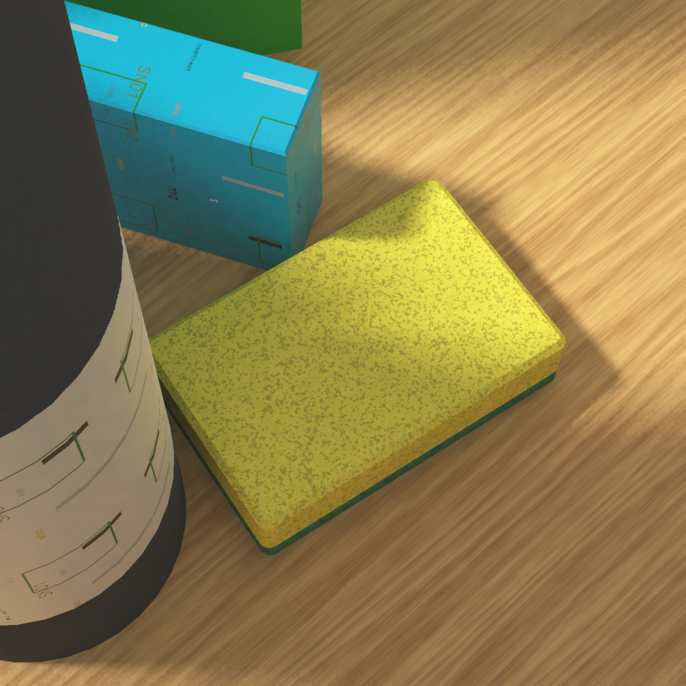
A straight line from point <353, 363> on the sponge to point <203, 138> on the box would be 3.1 inches long.
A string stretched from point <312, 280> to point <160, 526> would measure 3.6 inches.
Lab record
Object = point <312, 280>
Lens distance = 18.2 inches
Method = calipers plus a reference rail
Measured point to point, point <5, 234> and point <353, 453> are 8 inches apart.
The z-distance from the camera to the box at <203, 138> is 17.1 inches.
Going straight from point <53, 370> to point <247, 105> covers 6.2 inches.
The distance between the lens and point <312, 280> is 18.2 inches.
